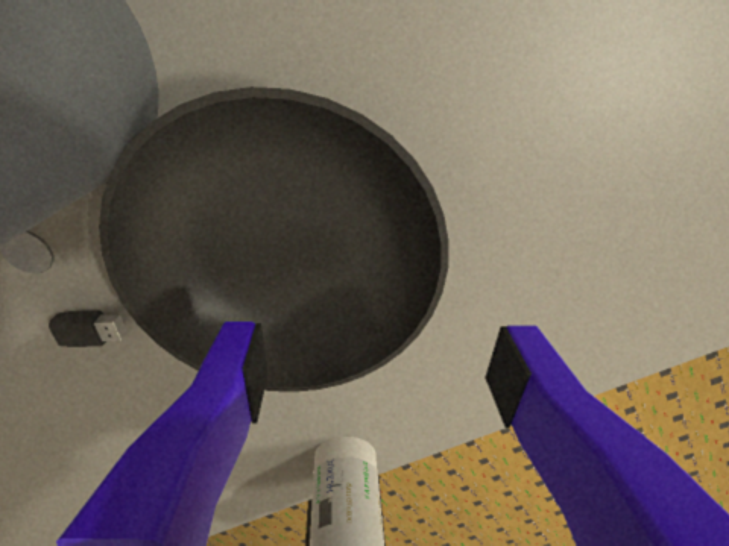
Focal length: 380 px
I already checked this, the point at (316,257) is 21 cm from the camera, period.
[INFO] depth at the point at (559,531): 252 cm.
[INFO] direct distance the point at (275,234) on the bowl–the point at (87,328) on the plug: 12.7 cm.
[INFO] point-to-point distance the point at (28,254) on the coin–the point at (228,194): 12.2 cm.
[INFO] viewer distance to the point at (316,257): 21 cm.
